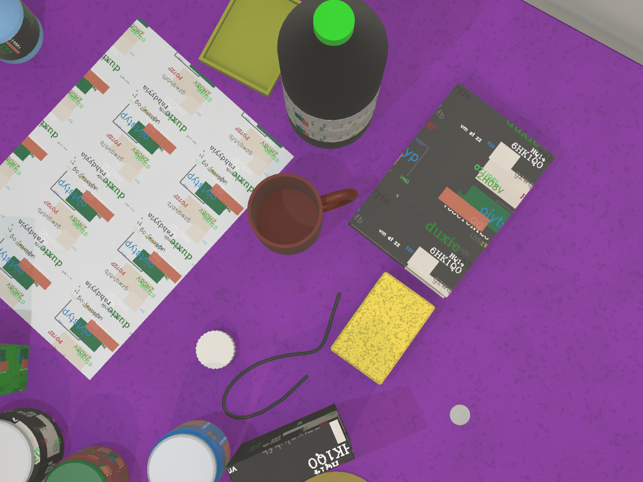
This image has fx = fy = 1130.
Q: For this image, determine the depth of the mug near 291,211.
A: 1.111 m
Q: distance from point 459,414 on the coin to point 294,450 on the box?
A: 0.239 m
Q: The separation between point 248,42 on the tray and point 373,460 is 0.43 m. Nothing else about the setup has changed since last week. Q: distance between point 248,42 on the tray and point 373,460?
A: 0.43 m
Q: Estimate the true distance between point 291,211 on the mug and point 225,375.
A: 0.173 m
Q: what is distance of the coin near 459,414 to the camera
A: 1.098 m
